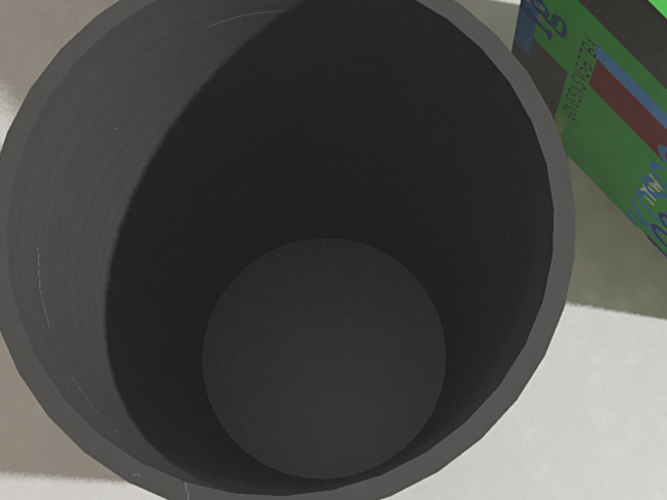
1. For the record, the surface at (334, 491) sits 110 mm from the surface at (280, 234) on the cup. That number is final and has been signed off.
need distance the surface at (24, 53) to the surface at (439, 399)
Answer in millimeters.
The straight-line distance between the surface at (24, 53) and the surface at (439, 399) is 115 mm.
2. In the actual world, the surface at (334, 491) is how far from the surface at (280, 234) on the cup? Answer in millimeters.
The 3D distance between the surface at (280, 234) on the cup and the surface at (334, 491) comes to 110 mm.
